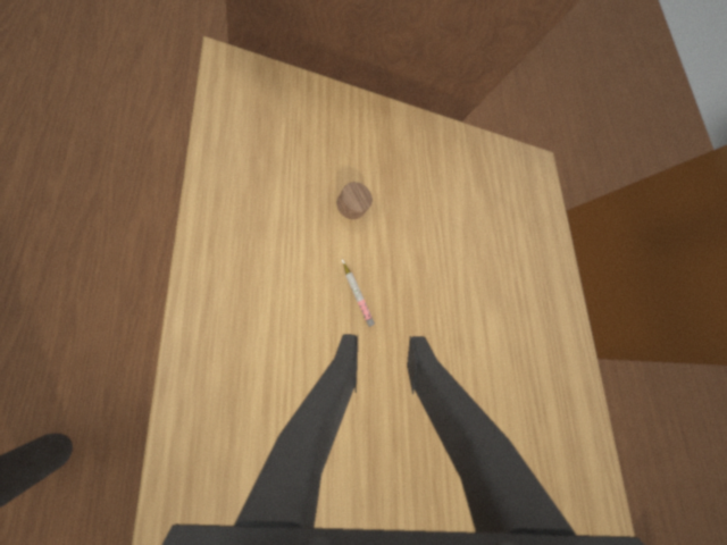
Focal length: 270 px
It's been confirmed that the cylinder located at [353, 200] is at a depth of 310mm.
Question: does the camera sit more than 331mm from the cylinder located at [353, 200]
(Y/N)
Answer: N

